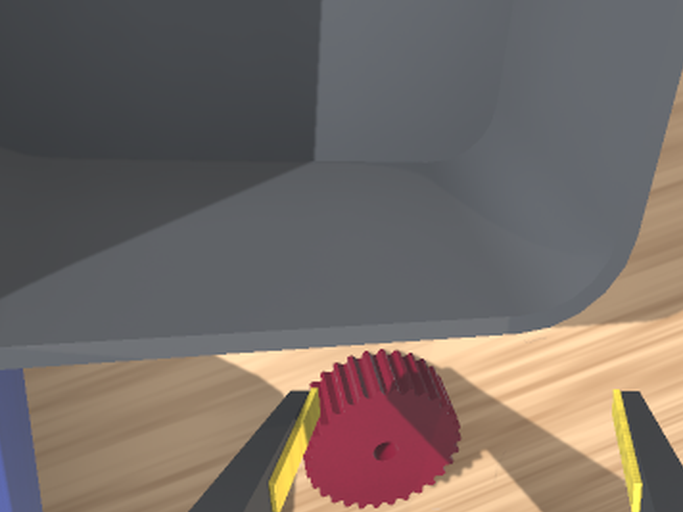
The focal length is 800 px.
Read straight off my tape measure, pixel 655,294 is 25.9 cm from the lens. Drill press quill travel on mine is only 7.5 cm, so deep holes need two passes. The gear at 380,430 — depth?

About 24.1 cm

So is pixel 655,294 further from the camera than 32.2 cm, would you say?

No

